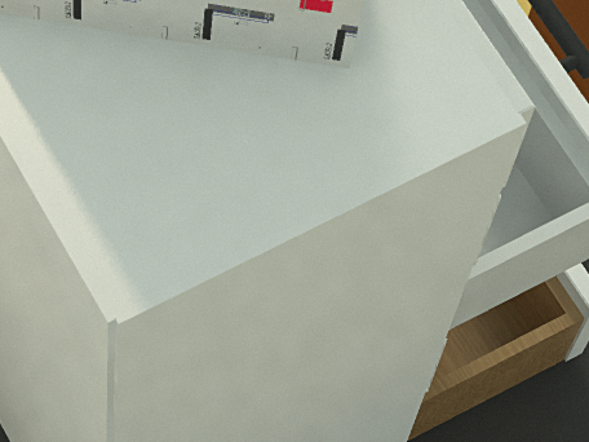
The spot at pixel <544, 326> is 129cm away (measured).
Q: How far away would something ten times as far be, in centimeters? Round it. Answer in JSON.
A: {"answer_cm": 1290}
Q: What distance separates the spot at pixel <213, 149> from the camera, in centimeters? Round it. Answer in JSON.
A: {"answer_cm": 91}
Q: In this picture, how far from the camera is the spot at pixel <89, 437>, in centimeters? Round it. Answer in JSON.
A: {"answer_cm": 104}
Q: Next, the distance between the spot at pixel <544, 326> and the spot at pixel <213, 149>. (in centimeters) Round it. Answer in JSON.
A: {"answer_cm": 42}
